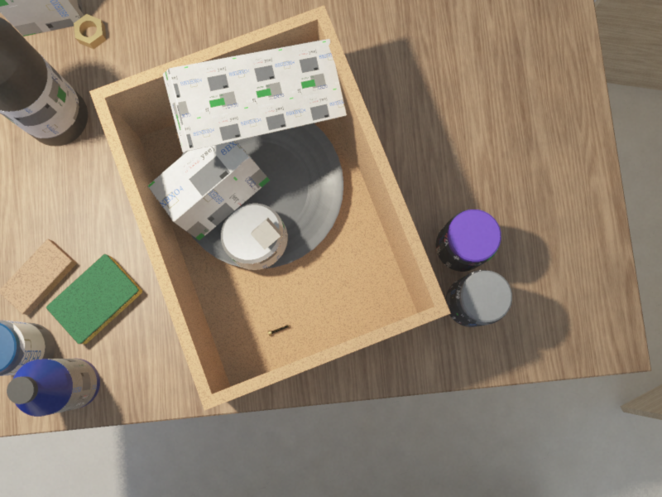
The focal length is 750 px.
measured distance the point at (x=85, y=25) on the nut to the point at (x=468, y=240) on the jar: 62.3 centimeters.
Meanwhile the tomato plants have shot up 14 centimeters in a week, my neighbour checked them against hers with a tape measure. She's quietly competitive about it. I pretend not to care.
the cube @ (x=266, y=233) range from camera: 94.6 centimeters.
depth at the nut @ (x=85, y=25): 107.3 centimeters.
